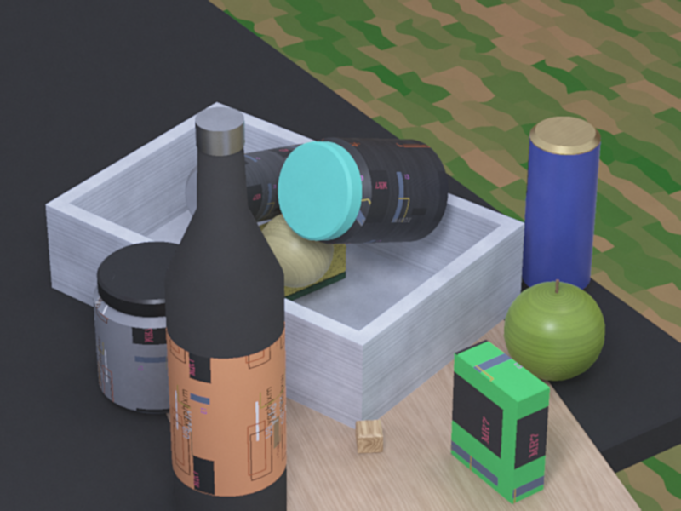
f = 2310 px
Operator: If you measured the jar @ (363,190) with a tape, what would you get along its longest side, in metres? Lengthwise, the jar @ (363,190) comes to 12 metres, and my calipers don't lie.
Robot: About 0.13 metres, going by the photo. Is 12 metres a typo?
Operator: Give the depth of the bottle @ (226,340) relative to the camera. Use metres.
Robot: 1.44 metres
